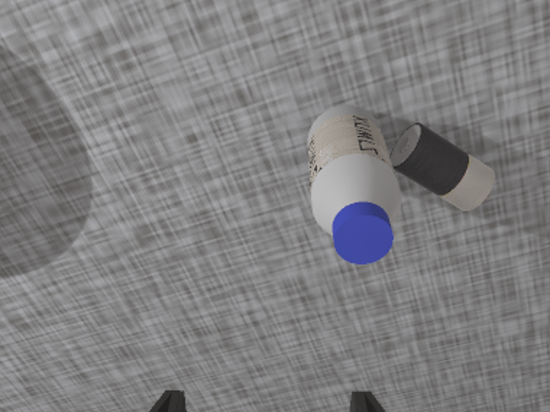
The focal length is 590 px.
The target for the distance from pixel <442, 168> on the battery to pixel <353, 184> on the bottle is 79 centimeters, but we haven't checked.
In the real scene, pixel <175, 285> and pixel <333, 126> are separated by 19 centimeters, point to point.
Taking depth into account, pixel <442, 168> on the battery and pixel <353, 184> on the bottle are 9 centimeters apart.
